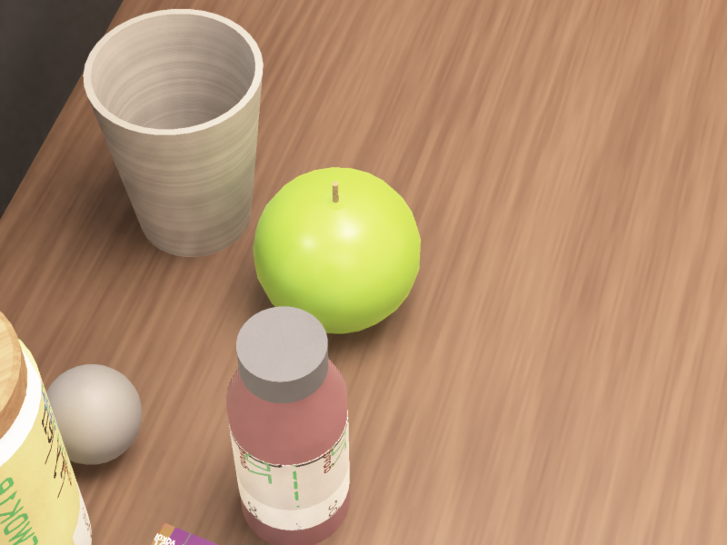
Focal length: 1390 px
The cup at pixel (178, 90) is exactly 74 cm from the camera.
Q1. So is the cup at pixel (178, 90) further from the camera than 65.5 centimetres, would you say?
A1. yes

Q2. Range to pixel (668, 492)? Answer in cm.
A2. 66.2

